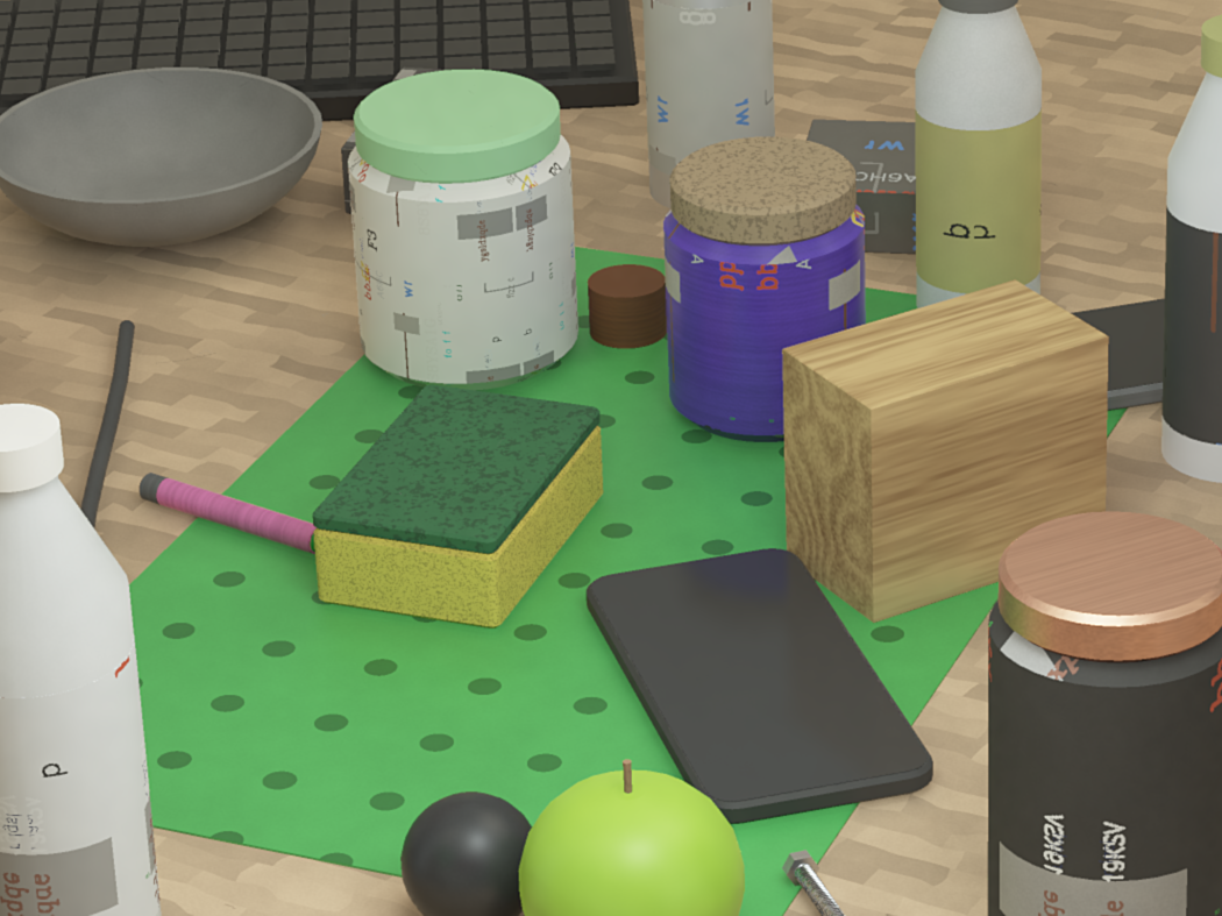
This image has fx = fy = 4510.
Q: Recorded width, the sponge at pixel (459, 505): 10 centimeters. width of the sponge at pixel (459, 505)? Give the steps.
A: True span = 10.0 cm (as stated)
No estimate is needed, so the answer is 10.0 cm.
